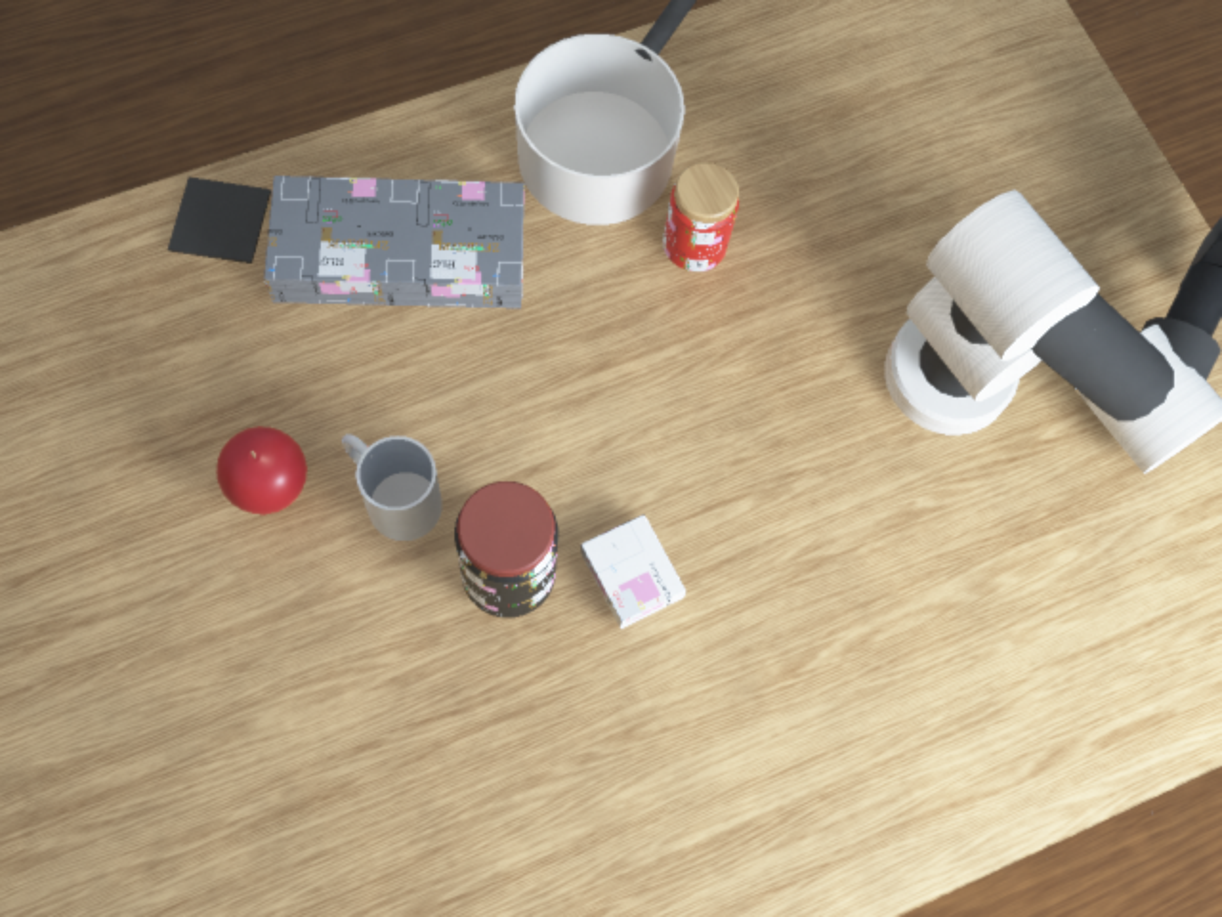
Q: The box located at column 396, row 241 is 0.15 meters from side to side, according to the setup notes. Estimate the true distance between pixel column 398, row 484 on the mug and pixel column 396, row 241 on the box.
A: About 0.29 meters.
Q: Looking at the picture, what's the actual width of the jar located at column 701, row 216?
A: About 0.08 meters.
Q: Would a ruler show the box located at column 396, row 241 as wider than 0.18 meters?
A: No.
